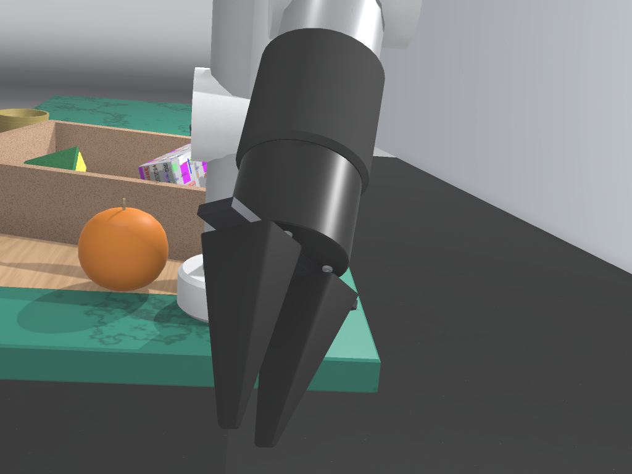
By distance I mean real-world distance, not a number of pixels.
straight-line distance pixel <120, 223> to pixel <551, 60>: 351.4 centimetres
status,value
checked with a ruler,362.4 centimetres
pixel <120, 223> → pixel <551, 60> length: 362.4 centimetres
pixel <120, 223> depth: 72.3 centimetres
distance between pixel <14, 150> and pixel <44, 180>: 20.2 centimetres
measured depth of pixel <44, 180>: 85.8 centimetres
